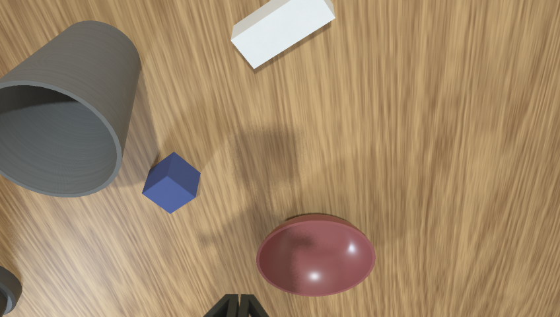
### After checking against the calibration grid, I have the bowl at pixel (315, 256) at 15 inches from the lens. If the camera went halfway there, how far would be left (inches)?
That comes to 7.5 inches.

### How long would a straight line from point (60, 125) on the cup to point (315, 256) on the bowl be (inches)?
A straight line from point (60, 125) on the cup to point (315, 256) on the bowl would be 8.3 inches long.

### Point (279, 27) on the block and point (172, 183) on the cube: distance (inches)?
Point (279, 27) on the block and point (172, 183) on the cube are 4.8 inches apart.

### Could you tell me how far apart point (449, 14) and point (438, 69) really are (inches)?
The distance from point (449, 14) to point (438, 69) is 1.3 inches.

